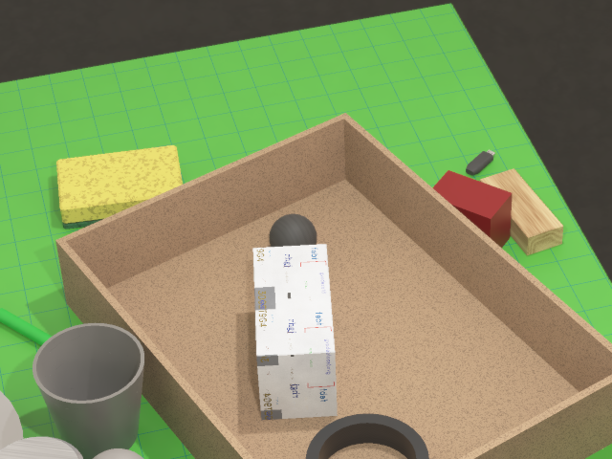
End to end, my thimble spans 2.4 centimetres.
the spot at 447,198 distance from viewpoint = 156 centimetres.
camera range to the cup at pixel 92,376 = 144 centimetres.
